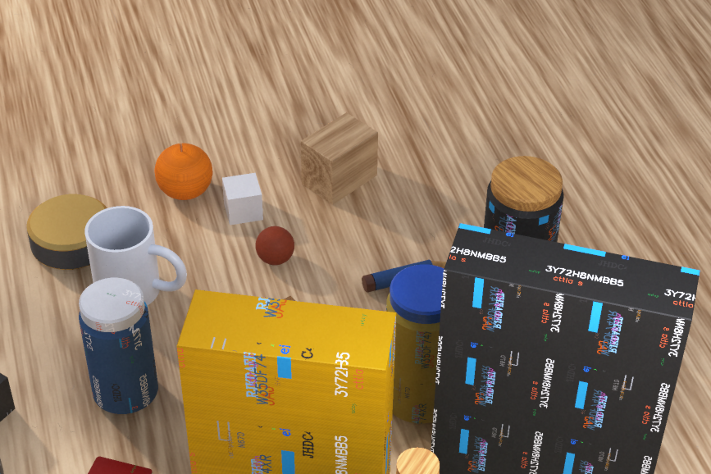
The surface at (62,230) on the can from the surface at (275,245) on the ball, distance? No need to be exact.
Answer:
22 centimeters.
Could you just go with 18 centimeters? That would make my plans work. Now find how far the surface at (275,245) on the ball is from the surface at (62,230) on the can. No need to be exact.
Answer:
22 centimeters.
